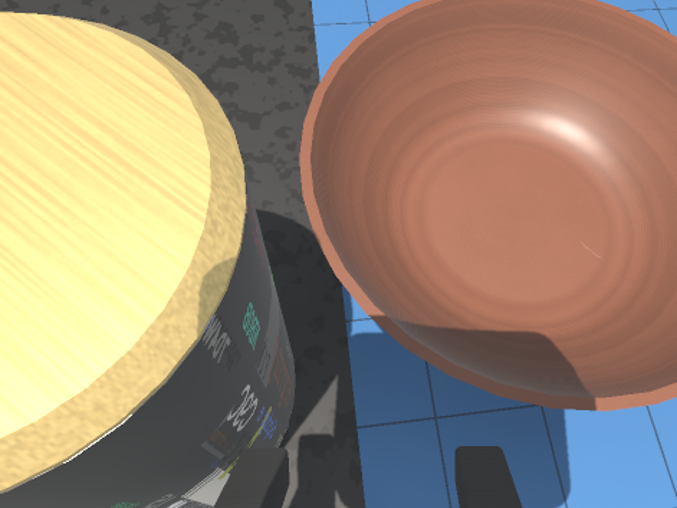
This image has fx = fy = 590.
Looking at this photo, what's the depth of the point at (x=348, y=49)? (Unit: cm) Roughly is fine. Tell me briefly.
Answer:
I'd estimate 18 centimeters.
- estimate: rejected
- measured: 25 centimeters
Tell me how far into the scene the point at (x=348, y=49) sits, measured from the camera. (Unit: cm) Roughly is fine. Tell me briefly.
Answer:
From what you told me, 25 centimeters.
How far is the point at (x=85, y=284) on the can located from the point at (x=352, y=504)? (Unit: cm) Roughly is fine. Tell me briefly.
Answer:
16 centimeters
